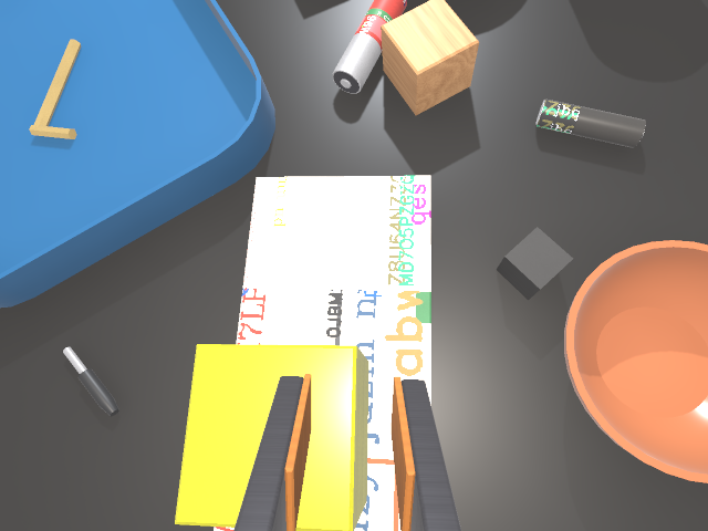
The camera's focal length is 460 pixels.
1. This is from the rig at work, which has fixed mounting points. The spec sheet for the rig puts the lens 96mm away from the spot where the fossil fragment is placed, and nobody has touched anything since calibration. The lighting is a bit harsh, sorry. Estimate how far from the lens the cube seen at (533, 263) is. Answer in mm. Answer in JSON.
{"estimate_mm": 208}
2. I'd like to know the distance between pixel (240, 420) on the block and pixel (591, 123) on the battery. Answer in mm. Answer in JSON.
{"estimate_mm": 217}
